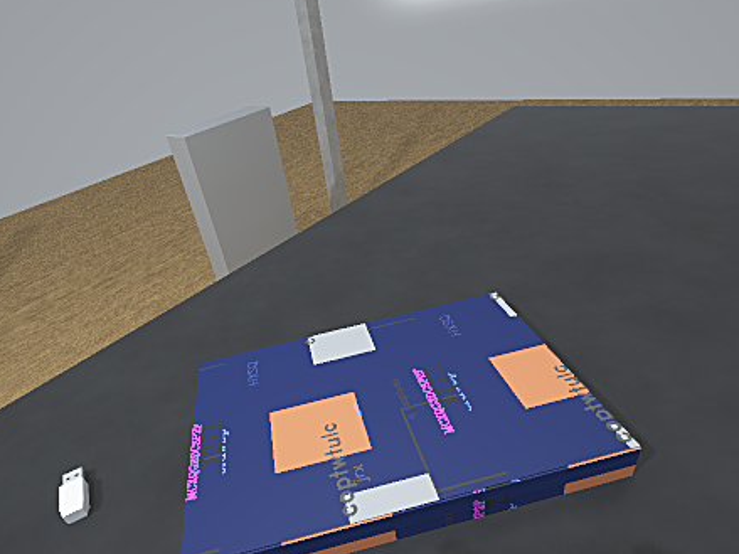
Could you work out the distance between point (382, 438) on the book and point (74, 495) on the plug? 19.6 centimetres.
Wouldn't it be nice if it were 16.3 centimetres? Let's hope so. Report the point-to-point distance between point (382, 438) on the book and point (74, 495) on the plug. 19.6 centimetres.
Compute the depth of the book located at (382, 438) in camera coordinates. 26.6 centimetres.
